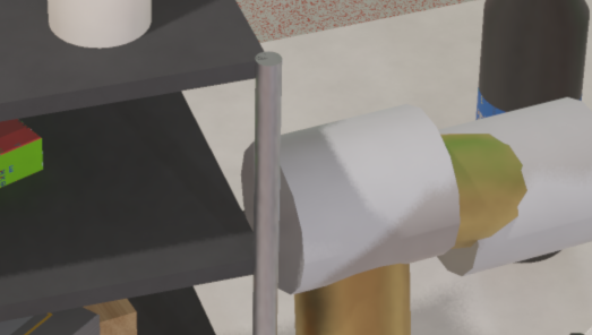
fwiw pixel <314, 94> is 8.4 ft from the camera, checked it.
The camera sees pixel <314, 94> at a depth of 8.4 ft.
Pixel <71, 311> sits 5.7 ft from the camera.
